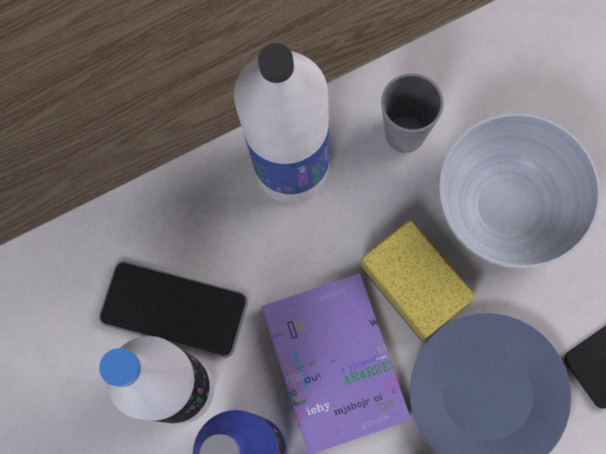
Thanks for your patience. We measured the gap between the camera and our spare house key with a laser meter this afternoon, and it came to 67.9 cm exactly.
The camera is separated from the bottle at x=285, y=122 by 83 cm.
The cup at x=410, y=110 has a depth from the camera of 107.2 cm.
